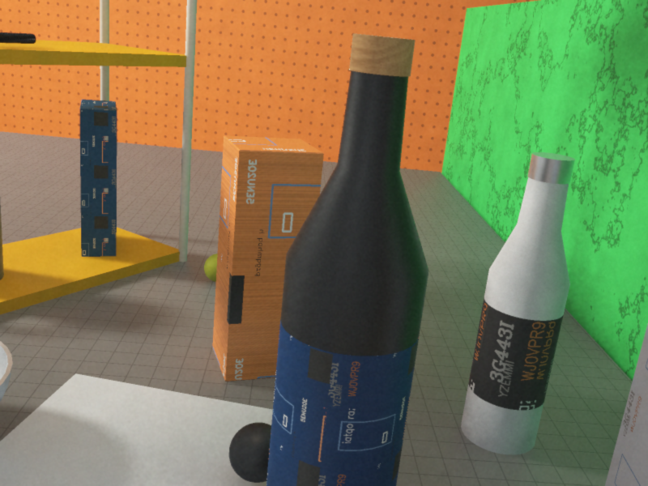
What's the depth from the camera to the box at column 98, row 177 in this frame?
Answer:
About 0.792 m.
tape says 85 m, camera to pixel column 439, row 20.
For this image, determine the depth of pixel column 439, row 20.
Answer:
85 m can't be right. It looks like about 2.497 m.
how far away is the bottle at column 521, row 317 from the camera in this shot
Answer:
About 0.497 m.
